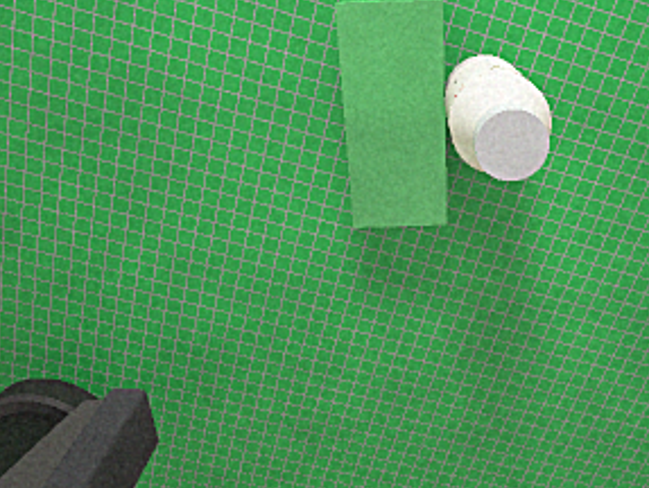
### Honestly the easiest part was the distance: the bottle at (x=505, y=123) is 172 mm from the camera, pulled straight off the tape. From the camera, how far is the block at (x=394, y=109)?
The block at (x=394, y=109) is at a depth of 232 mm.

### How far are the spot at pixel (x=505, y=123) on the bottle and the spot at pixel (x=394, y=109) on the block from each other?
The segment joining the spot at pixel (x=505, y=123) on the bottle and the spot at pixel (x=394, y=109) on the block has a length of 68 mm.

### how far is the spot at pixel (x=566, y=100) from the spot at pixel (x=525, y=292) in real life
The direct distance between the spot at pixel (x=525, y=292) and the spot at pixel (x=566, y=100) works out to 103 mm.

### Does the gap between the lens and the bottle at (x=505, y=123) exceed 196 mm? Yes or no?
No

